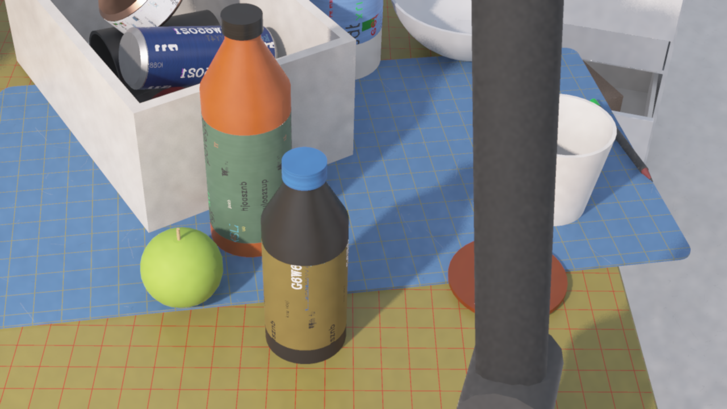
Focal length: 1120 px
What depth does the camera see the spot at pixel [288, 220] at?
744 mm

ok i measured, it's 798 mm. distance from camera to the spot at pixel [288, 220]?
798 mm

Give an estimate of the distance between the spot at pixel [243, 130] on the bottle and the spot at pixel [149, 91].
278 mm

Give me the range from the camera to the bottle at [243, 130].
880 mm

